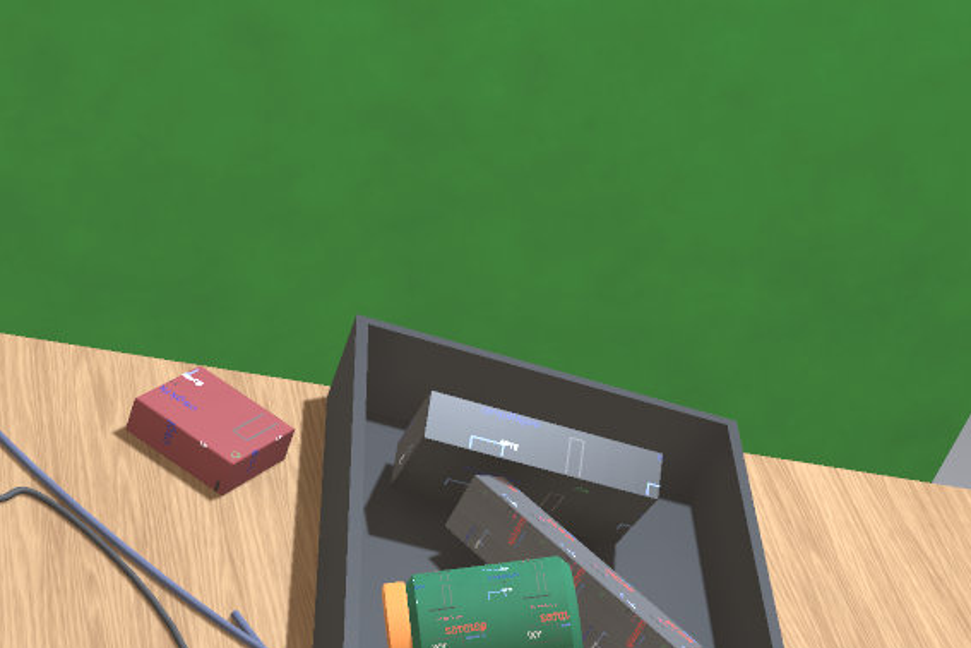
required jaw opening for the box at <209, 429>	0.09 m
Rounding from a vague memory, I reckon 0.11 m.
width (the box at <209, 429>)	0.09 m
